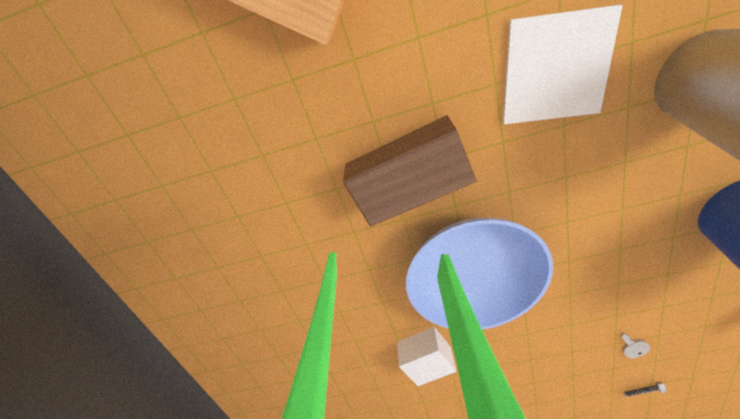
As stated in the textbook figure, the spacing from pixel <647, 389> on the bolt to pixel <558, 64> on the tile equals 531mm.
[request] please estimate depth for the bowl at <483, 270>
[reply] ~431mm.
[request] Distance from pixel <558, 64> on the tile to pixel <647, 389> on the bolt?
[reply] 531mm.
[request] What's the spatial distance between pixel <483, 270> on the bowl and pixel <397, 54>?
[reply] ~262mm.
